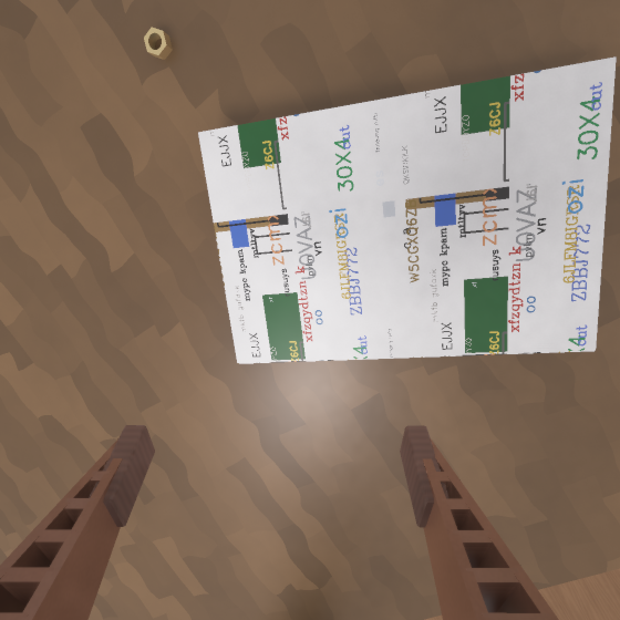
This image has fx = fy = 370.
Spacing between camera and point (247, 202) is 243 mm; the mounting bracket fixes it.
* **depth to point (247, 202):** 243 mm
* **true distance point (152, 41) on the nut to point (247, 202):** 134 mm
